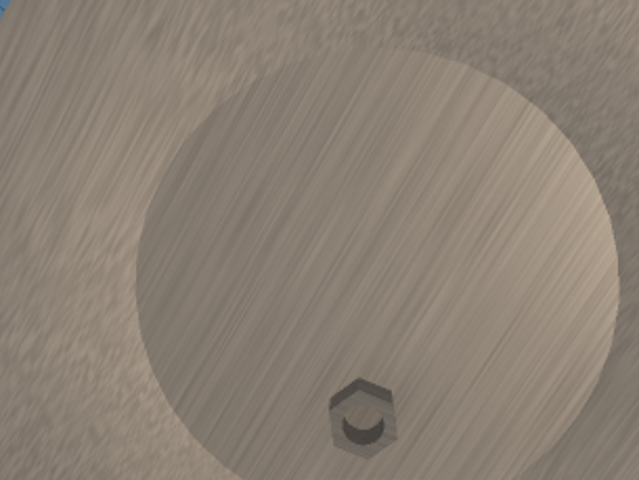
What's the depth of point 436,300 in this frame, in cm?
15.8
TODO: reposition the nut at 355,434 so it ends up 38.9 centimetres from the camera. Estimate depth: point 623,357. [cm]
15.6
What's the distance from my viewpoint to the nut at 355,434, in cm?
16.1
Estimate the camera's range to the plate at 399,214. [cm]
15.5
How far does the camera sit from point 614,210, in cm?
15.1
